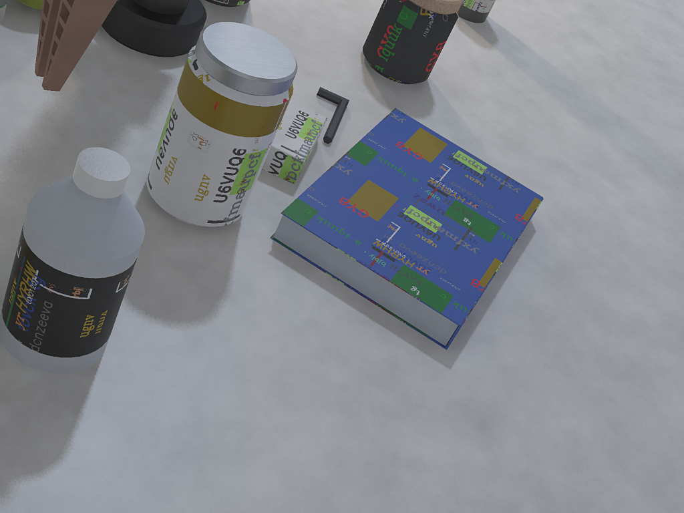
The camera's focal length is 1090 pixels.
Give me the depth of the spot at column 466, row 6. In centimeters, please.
Approx. 130 centimeters.
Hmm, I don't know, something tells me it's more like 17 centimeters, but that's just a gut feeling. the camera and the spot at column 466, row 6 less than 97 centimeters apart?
No.
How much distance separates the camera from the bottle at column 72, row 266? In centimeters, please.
Approx. 62 centimeters.
